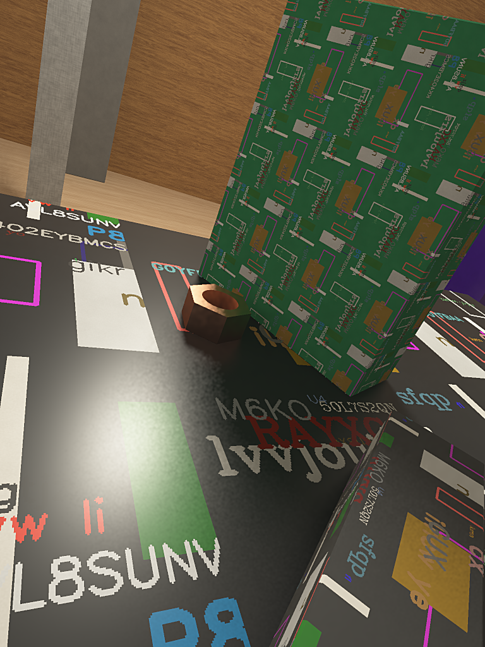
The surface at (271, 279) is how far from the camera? 30.2 centimeters
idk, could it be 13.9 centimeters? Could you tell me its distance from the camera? 30.2 centimeters
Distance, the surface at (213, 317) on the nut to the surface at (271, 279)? 6.1 centimeters
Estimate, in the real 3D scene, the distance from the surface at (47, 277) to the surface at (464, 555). 25.5 centimeters
